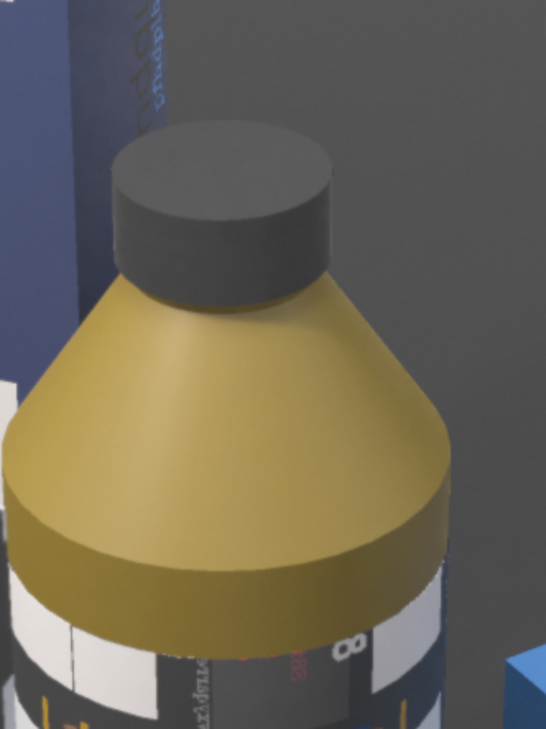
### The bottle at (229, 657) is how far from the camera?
449 mm

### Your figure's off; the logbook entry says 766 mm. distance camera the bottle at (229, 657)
766 mm

